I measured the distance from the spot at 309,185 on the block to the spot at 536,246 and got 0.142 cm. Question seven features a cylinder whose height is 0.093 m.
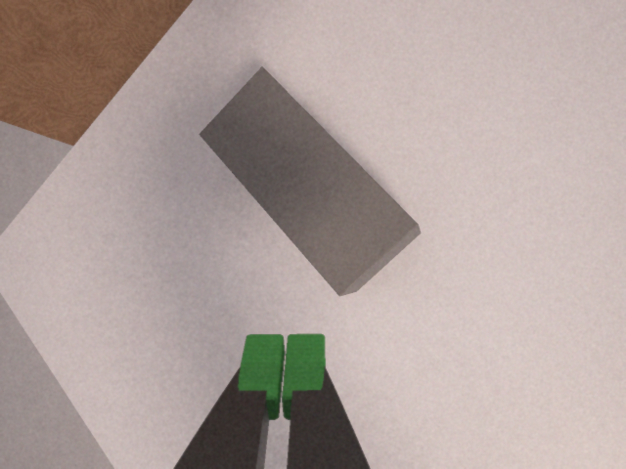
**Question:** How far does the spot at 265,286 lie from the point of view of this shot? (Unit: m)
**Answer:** 0.295 m

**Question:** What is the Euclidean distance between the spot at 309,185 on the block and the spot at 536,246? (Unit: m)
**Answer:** I think there's been a mix-up: it looks like 0.142 m, not 0.142 cm.

